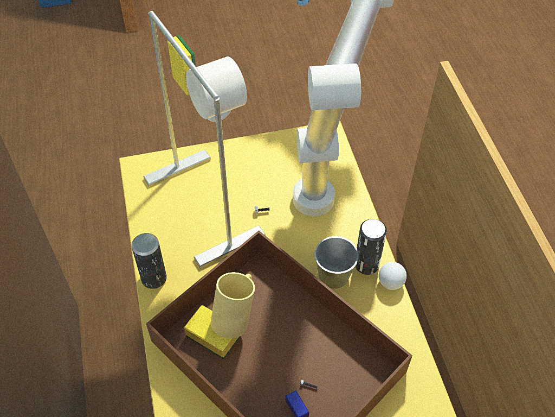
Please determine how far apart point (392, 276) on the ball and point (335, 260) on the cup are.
5.2 in
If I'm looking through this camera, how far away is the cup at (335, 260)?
59.5 in
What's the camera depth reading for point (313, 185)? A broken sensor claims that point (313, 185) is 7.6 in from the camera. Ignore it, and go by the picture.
60.5 in
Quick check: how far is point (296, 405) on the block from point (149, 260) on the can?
15.5 in
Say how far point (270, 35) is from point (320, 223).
60.8 in
